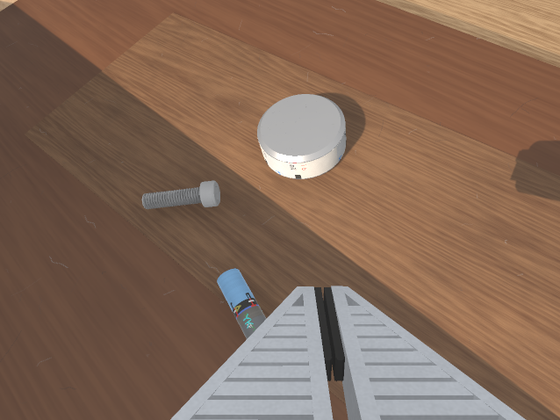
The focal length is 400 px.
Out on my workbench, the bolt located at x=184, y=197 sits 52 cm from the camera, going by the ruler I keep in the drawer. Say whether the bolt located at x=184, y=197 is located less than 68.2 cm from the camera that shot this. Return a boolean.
true
